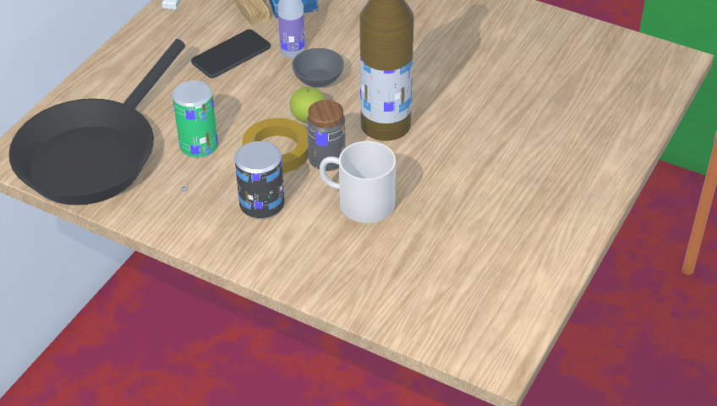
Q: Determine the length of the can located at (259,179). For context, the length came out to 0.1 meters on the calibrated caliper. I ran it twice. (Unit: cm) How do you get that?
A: Actual size = 10.0 cm, as given
No estimate is needed, so the answer is 10.0 cm.
